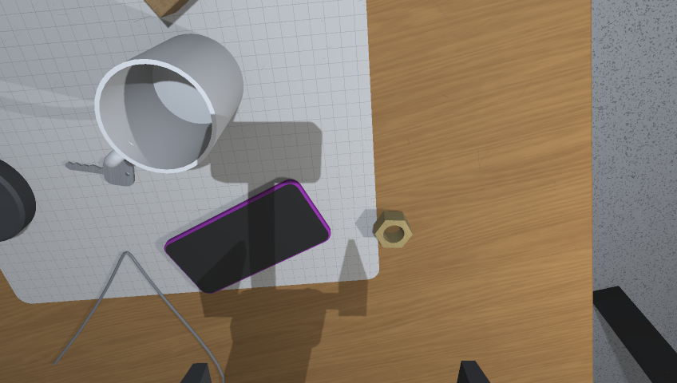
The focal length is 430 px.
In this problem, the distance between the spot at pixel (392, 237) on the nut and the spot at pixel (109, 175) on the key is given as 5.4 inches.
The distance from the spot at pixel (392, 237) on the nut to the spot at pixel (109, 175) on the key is 5.4 inches.
